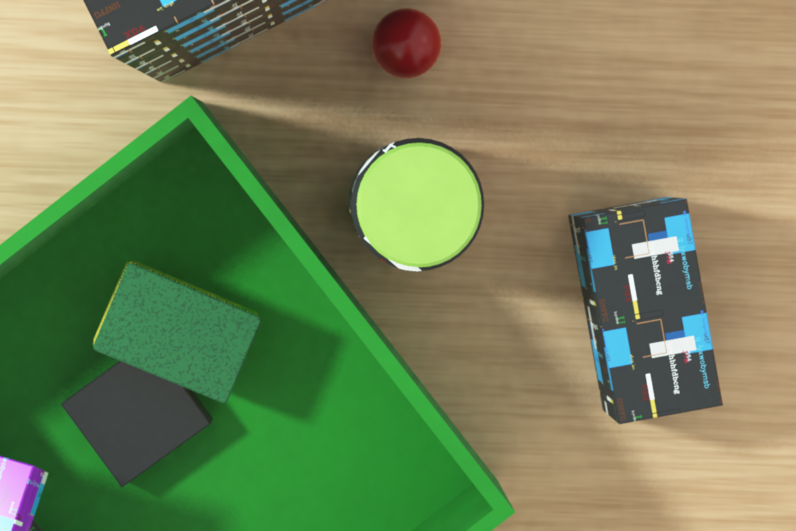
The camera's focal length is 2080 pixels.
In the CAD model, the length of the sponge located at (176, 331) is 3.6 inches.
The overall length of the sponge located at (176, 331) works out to 3.6 inches.
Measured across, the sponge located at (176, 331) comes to 2.4 inches.
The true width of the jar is 3.1 inches.
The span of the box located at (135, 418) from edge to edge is 2.6 inches.
